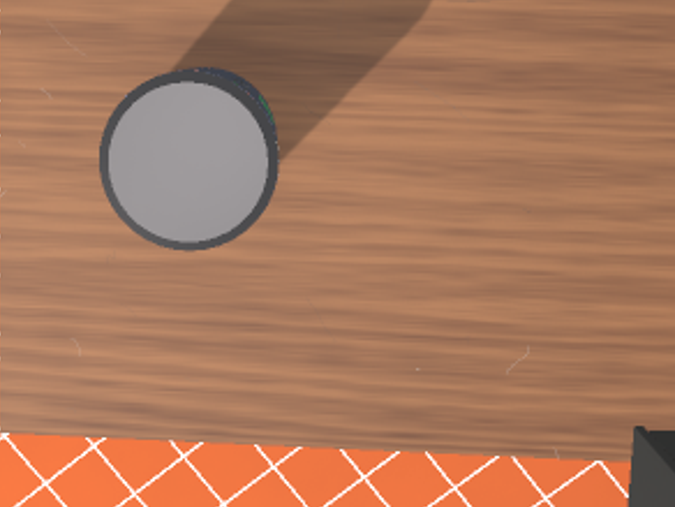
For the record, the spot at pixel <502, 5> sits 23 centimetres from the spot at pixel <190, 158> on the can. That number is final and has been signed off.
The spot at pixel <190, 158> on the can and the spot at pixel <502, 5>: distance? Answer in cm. 23
